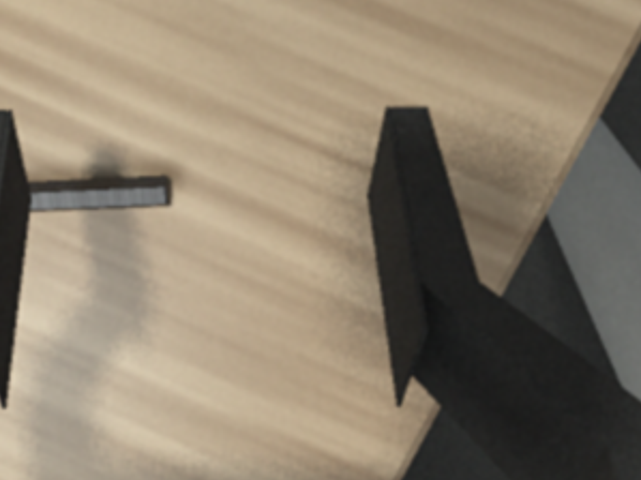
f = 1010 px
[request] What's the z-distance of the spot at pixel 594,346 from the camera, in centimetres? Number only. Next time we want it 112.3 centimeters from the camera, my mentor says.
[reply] 123.9
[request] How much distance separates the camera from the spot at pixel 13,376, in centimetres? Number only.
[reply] 20.9
